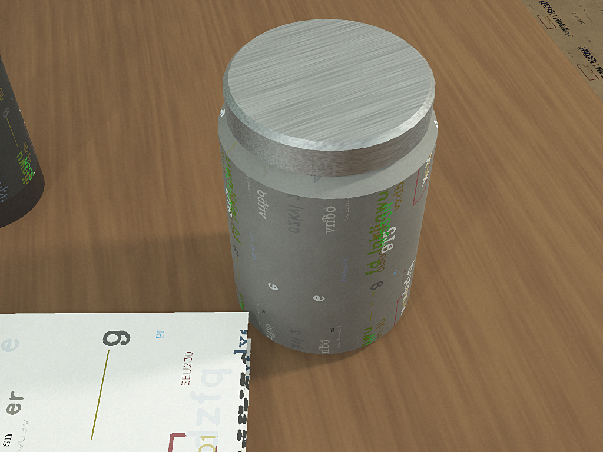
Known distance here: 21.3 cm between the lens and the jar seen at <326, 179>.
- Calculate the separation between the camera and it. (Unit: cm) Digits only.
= 21.3
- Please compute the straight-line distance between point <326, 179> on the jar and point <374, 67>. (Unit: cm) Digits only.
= 4
